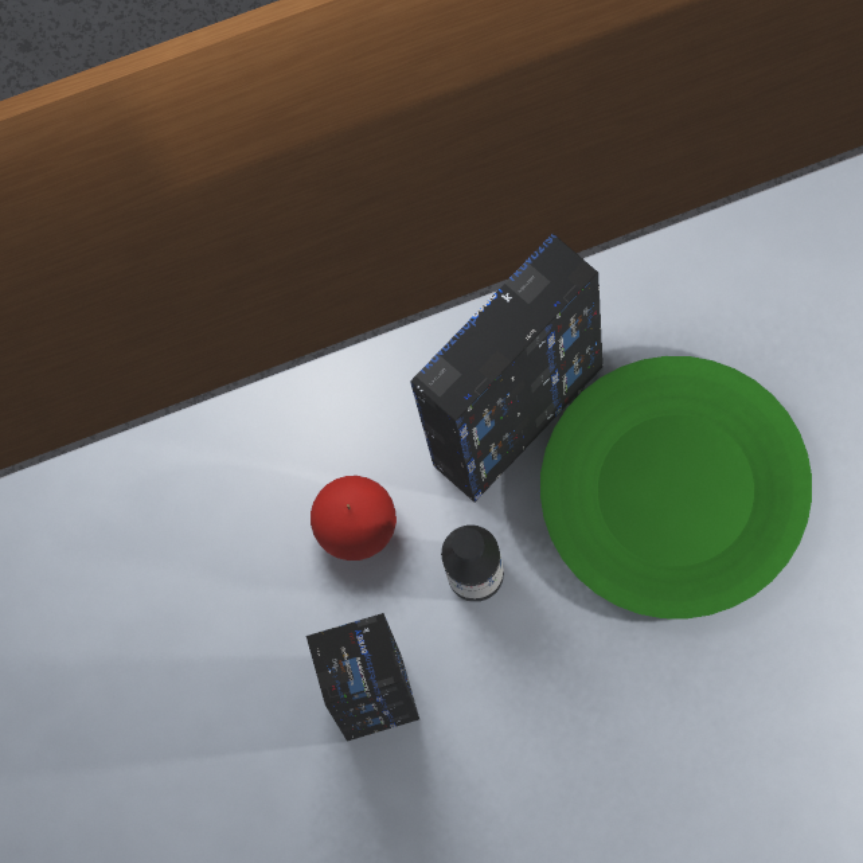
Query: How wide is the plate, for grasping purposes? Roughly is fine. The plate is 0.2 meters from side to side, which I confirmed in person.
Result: 0.2 meters
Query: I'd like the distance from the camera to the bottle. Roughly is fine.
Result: 2 meters
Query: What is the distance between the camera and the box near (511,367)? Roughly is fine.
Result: 1.9 meters
